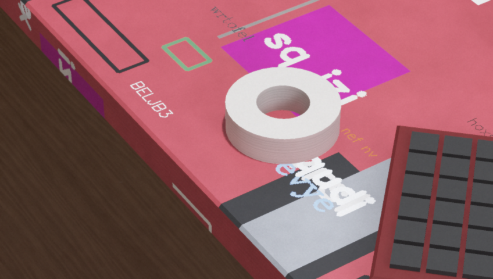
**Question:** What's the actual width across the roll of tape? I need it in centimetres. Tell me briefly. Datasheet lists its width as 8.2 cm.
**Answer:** From what you told me, 8.2 cm.

